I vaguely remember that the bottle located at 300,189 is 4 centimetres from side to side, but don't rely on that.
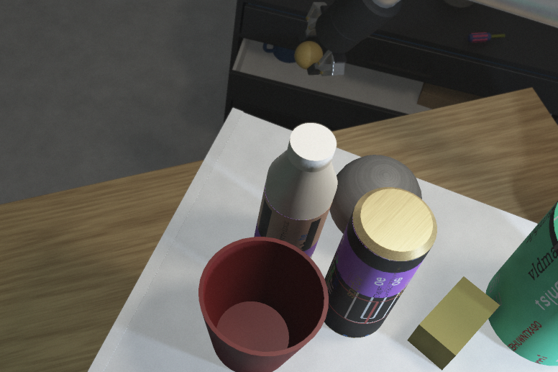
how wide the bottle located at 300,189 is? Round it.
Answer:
The true width of the bottle located at 300,189 is 5 centimetres.
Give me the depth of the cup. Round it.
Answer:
Relative to the camera, the cup sits at a depth of 57 centimetres.
